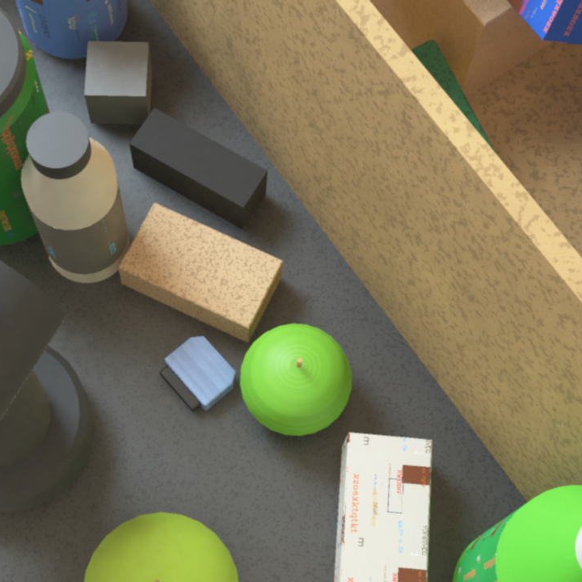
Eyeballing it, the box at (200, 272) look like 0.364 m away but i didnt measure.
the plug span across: 0.032 m.
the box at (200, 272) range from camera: 0.676 m.
